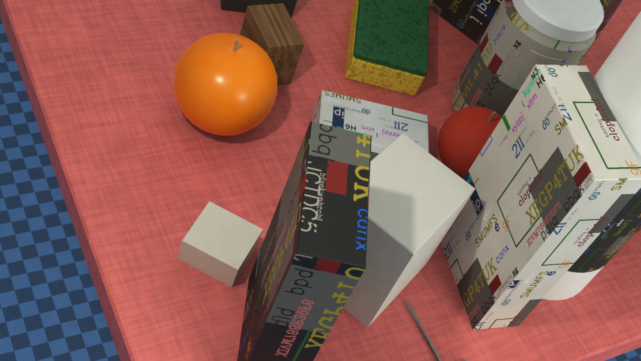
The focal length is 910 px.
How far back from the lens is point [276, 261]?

0.511 m

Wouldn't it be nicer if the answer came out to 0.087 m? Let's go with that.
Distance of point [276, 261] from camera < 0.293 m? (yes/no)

No

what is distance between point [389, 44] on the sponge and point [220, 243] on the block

0.26 m

